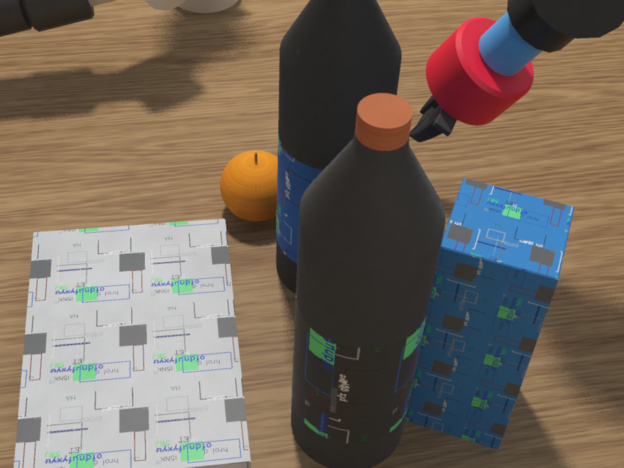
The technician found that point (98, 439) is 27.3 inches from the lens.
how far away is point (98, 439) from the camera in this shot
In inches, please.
27.3 inches, going by the figure you gave.

